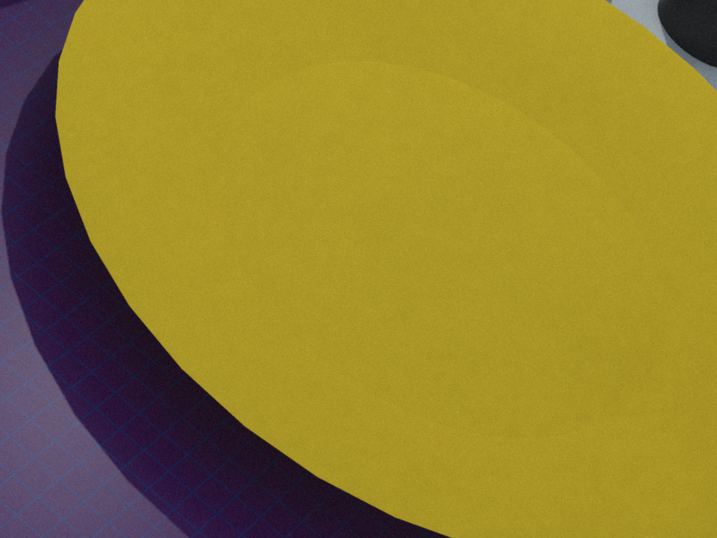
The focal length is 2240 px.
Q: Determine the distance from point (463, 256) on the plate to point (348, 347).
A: about 6.2 centimetres
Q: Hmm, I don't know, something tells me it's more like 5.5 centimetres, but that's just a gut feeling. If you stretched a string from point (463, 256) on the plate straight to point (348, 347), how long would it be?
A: about 6.2 centimetres
